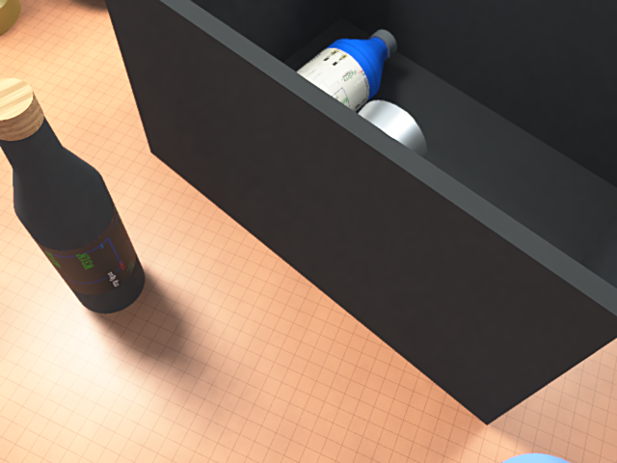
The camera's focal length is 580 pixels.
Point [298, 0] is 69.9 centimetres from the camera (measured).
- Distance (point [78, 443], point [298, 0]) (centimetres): 53.7
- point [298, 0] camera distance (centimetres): 69.9
